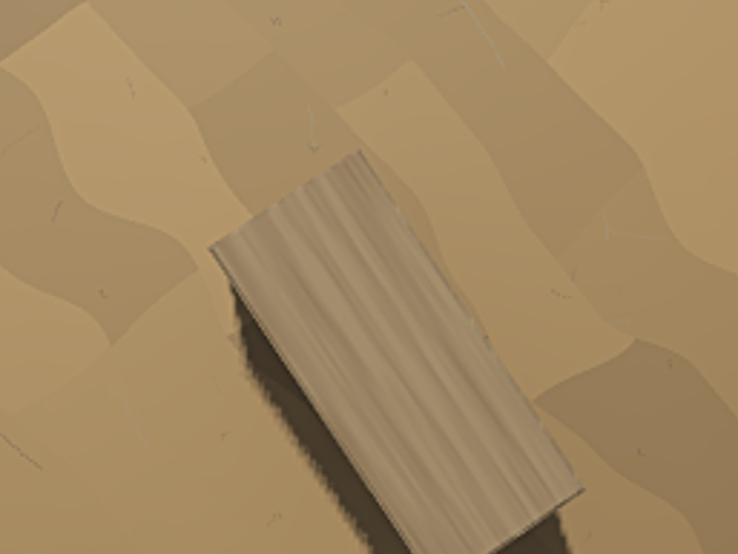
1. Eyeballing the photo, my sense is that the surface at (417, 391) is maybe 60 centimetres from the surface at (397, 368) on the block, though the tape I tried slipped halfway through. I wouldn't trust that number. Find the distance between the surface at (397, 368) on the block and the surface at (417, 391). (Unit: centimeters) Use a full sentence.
The direct distance between the surface at (397, 368) on the block and the surface at (417, 391) works out to 0.6 centimetres.
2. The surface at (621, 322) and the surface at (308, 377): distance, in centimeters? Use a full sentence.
The distance from the surface at (621, 322) to the surface at (308, 377) is 9.6 centimetres.
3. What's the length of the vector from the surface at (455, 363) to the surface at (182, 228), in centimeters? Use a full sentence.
Measured in 3D, the distance from the surface at (455, 363) to the surface at (182, 228) is 8.9 centimetres.
